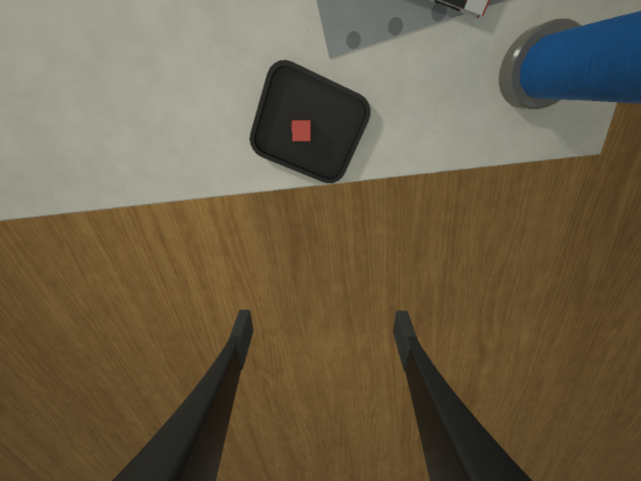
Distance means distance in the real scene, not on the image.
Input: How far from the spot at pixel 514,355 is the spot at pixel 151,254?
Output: 1.825 meters
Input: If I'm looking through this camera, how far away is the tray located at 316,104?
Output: 0.36 meters
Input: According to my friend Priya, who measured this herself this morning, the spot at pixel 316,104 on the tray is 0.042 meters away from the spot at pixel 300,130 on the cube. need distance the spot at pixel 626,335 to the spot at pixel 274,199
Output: 1.854 meters
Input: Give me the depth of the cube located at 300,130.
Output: 0.355 meters
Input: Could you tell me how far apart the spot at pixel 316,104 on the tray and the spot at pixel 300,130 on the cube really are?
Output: 0.042 meters
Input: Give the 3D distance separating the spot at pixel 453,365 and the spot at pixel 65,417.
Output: 2.31 meters
